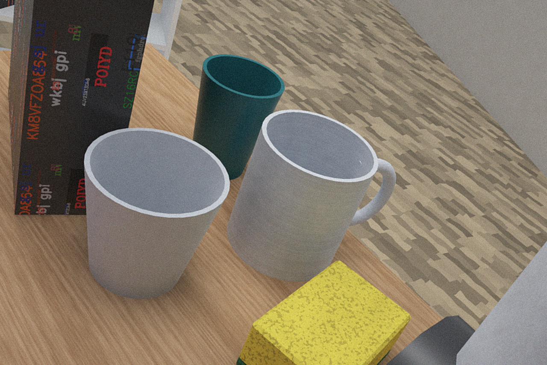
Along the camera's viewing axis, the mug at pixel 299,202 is 393 mm out.
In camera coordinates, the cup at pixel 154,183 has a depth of 404 mm.
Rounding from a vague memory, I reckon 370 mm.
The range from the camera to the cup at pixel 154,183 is 404 mm.
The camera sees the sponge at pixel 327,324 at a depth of 357 mm.
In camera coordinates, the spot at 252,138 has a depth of 483 mm.
